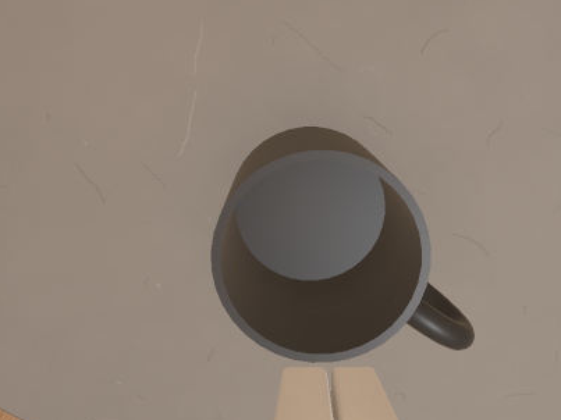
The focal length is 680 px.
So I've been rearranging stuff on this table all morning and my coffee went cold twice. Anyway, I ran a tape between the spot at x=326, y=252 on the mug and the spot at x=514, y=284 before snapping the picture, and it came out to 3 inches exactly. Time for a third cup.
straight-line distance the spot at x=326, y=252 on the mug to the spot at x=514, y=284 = 3 inches.
